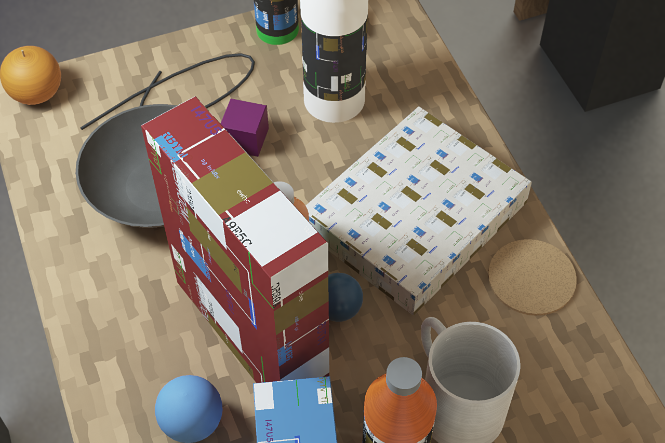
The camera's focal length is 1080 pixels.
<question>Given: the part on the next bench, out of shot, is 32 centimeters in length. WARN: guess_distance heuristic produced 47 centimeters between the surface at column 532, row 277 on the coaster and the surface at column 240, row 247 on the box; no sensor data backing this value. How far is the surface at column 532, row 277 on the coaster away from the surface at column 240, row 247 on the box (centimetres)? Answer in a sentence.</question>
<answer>That's roughly 41.7 centimeters.</answer>
